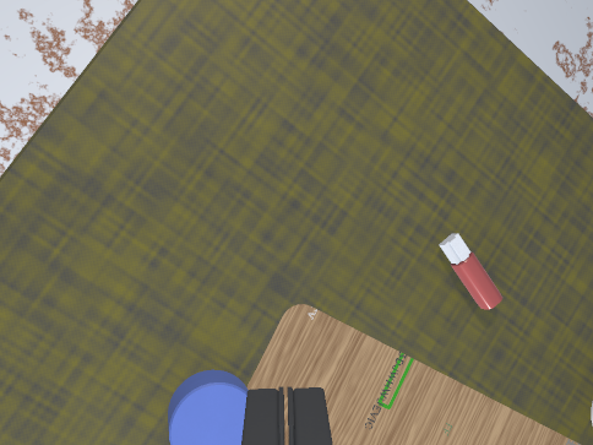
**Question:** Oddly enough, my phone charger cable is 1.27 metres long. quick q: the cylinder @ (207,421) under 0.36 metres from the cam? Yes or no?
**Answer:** yes

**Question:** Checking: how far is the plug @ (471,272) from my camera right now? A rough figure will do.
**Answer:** 0.31 metres

